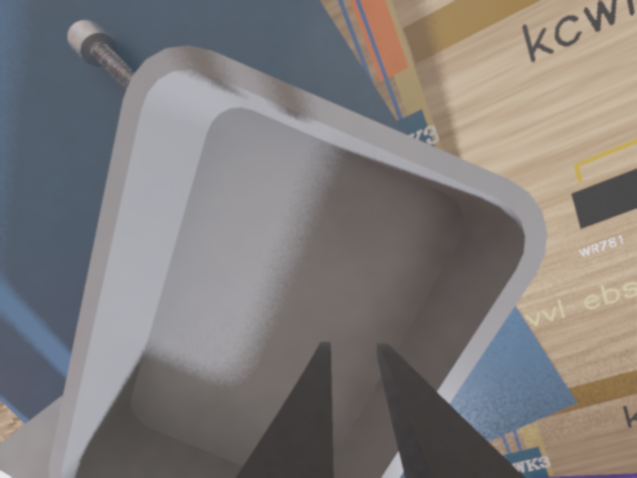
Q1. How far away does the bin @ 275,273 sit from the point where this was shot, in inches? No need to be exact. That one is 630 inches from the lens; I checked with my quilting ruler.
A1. I think there's been a mix-up: it looks like 7 inches, not 630 inches.

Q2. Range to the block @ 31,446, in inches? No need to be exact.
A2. 7 inches

